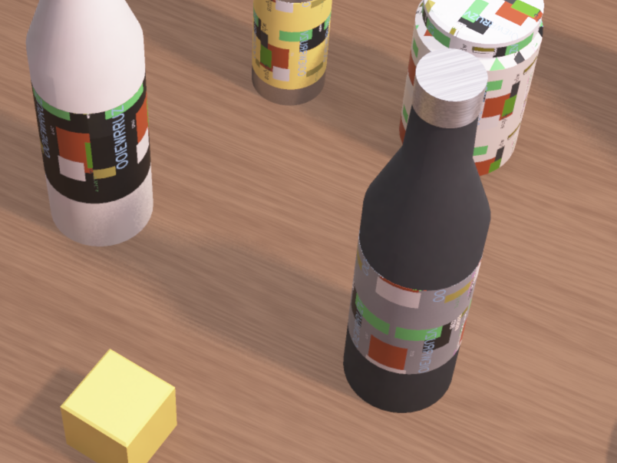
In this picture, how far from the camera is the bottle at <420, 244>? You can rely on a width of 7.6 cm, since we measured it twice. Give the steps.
Physical span ≈ 7.6 cm (given)
Edge pixels: (362, 216), (484, 245)
Apparent span = √((484 - 362)² + (245 - 216)²) = 125 px
Focal length ≈ 1470 px
Distance = focal length × physical span / apparent span = 1470 × 7.6 / 125 = 89.4 cm
